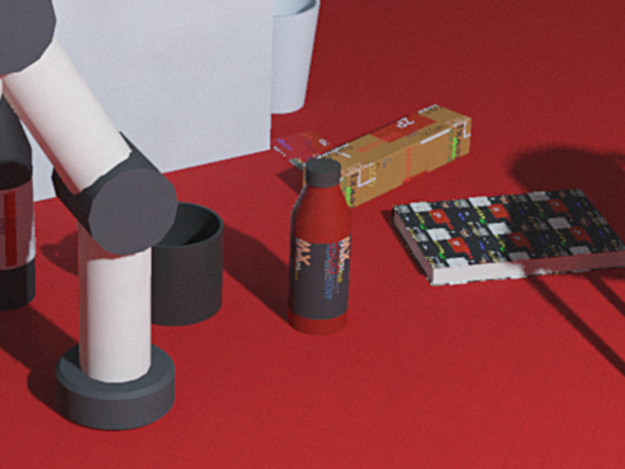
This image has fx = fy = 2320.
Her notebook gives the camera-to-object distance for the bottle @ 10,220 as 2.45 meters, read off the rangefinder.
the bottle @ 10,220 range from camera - 2.45 meters
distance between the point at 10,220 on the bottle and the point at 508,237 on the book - 0.57 meters
